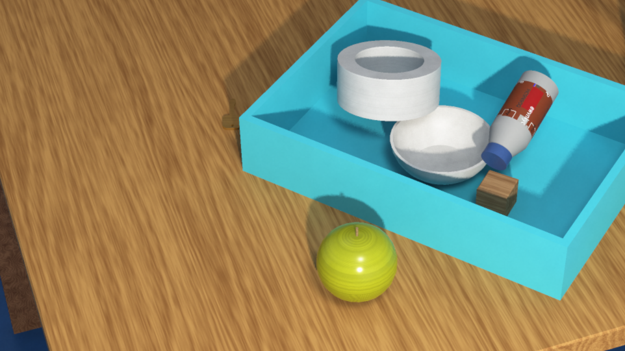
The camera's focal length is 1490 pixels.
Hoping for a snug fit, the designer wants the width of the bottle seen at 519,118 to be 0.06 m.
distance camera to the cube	1.55 m
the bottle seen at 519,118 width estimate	0.04 m
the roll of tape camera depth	1.58 m
